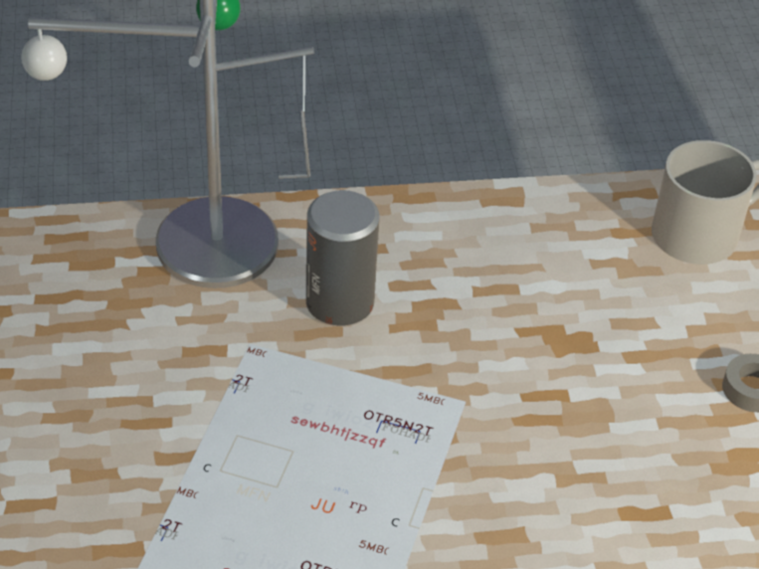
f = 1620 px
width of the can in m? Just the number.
0.06
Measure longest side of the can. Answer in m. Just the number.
0.13
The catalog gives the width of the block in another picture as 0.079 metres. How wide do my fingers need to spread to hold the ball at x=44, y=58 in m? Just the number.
0.04
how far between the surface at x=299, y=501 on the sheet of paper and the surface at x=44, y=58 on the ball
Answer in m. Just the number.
0.45
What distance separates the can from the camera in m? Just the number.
1.46
